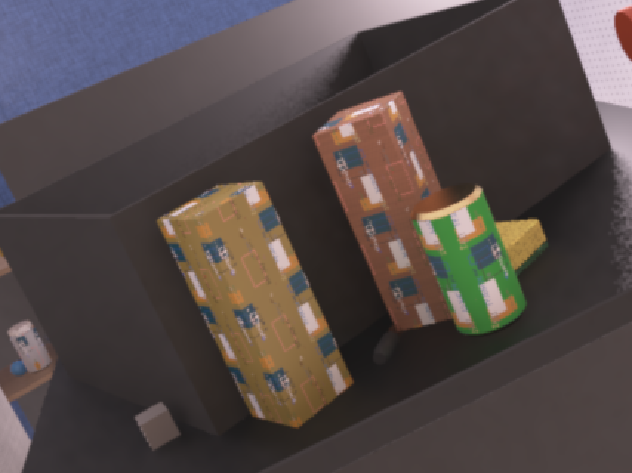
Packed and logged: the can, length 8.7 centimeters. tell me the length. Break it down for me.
Real span = 8.7 cm (your figure)
So the length is 8.7 cm.
